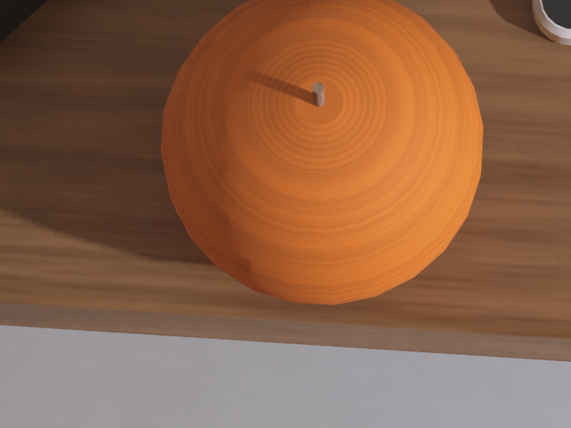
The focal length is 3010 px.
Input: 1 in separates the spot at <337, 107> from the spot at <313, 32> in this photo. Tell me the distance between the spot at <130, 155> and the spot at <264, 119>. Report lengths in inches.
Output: 3.9 in
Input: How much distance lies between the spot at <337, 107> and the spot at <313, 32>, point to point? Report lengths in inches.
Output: 1 in, going by the figure you gave.
